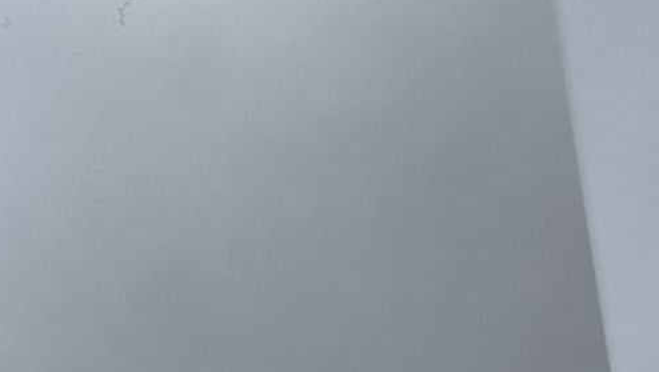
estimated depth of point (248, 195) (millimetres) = 214
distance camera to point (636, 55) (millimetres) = 200
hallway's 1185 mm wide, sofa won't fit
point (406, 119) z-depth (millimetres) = 204
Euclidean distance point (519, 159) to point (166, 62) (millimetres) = 86
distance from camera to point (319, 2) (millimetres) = 186
